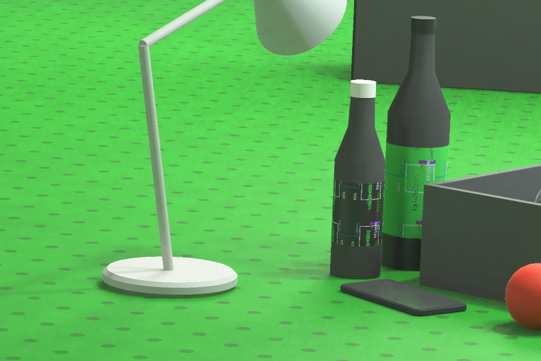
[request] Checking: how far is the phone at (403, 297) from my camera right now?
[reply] The phone at (403, 297) sits about 358 cm away.
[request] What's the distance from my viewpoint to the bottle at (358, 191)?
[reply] About 368 cm from the camera.
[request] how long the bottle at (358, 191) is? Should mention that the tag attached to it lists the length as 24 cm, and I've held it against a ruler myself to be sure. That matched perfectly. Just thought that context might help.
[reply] Based on your figure, 24 cm.
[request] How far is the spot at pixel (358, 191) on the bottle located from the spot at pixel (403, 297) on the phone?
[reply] Straight line: 17 cm.
